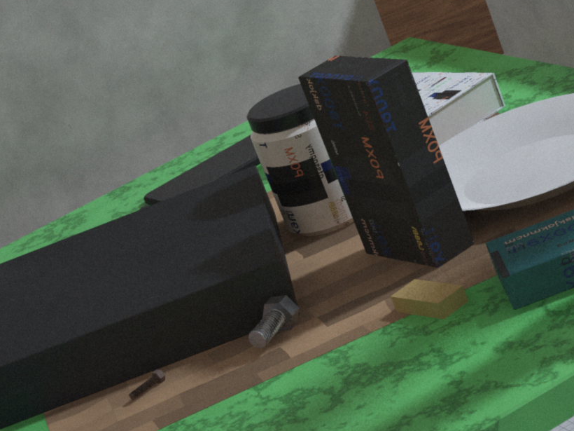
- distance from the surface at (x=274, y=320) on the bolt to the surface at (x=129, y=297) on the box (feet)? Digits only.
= 0.4
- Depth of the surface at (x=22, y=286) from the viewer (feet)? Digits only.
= 5.7
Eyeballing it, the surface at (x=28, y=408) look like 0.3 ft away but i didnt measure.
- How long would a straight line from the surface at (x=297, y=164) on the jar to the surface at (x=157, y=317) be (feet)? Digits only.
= 0.7
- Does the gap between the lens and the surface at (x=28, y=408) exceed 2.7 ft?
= Yep.
